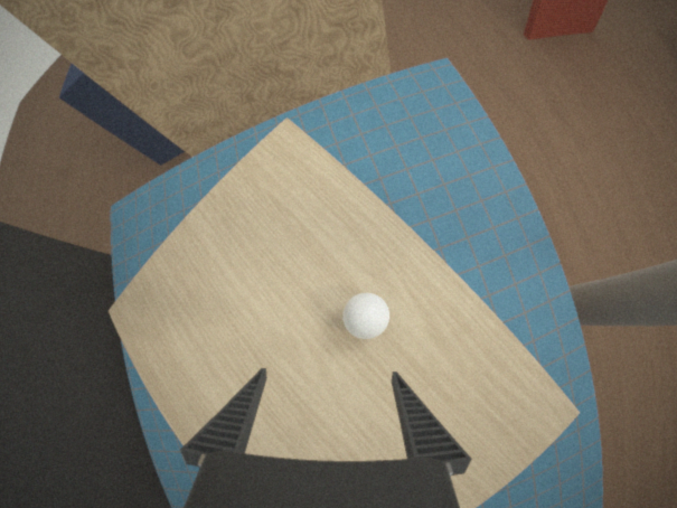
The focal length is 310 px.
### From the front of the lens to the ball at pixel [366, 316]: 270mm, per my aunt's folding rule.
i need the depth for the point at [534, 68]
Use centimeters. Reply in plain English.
126.8 centimeters from the camera.

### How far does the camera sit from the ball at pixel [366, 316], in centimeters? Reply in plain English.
That's 27 centimeters.

